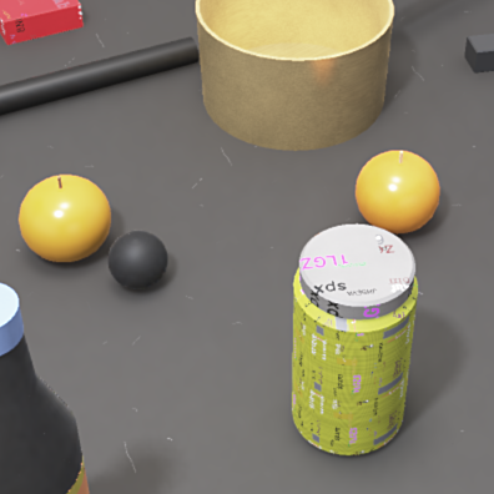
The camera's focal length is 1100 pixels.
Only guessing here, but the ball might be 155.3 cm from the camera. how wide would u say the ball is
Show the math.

Depth ≈ 78.9 cm
Edges: (107, 260), (167, 260)
Size in the image = 167 - 107 = 60 px
Real size = depth · size in the image / focal length = 78.9 · 60 / 1100 = 4.3 cm
